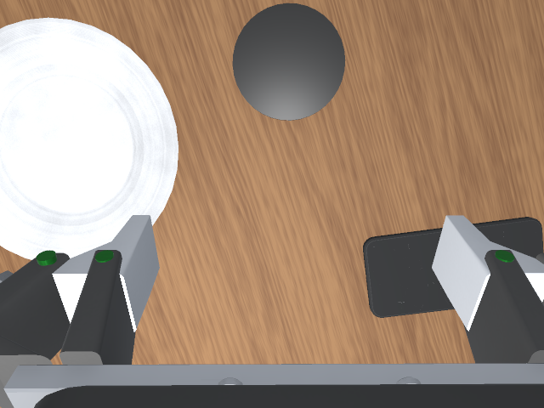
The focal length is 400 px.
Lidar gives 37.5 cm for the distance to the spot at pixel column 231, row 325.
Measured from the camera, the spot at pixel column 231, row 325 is 37.5 cm away.
